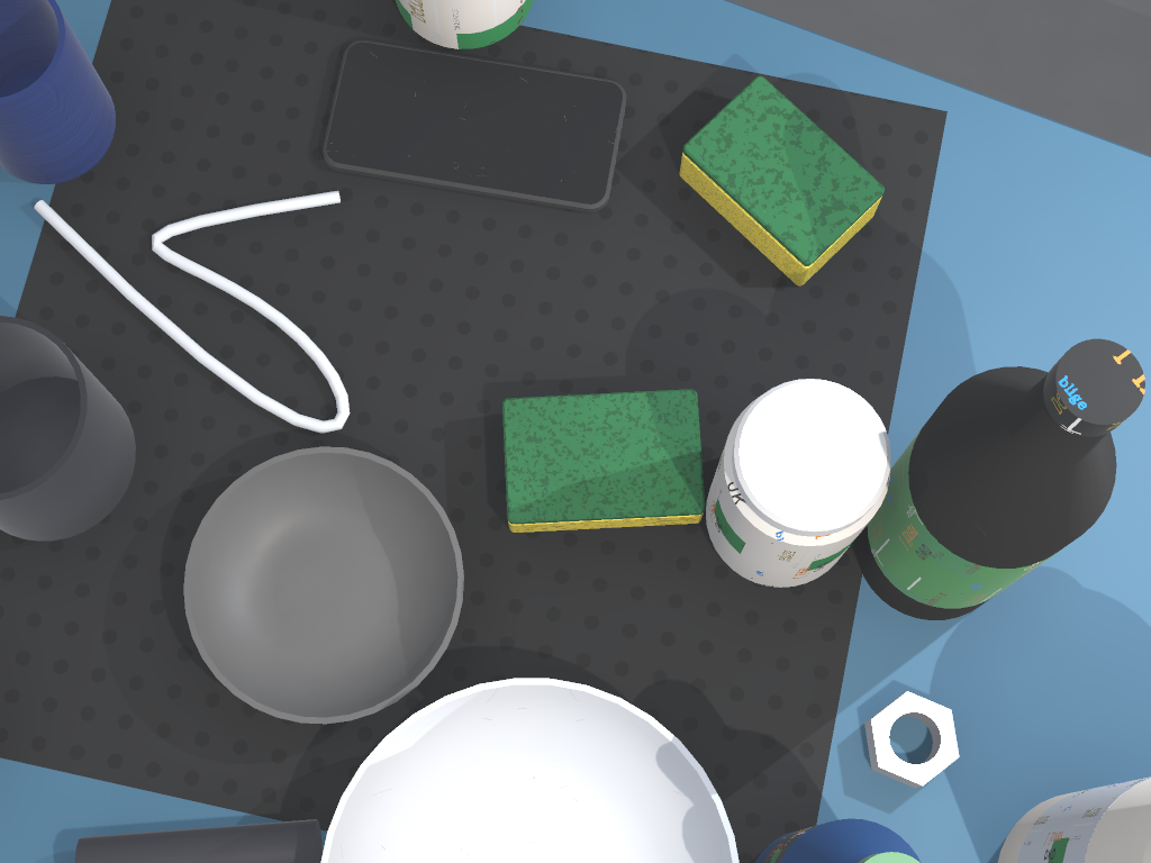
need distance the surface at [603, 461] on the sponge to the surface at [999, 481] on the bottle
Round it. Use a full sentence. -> From the surface at [603, 461] on the sponge to the surface at [999, 481] on the bottle it is 25 centimetres.
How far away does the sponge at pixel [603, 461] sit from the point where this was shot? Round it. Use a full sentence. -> The sponge at pixel [603, 461] is at a depth of 90 centimetres.
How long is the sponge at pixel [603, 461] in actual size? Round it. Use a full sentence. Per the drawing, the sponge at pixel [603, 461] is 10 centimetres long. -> Along its longest axis, the sponge at pixel [603, 461] measures 10 centimetres.
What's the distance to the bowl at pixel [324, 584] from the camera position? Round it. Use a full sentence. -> The distance between the lens and the bowl at pixel [324, 584] is 96 centimetres.
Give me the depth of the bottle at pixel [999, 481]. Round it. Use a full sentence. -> Seen from the camera, the bottle at pixel [999, 481] lies at a depth of 74 centimetres.
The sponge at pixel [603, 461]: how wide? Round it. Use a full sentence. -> The span of the sponge at pixel [603, 461] from edge to edge is 7 centimetres.
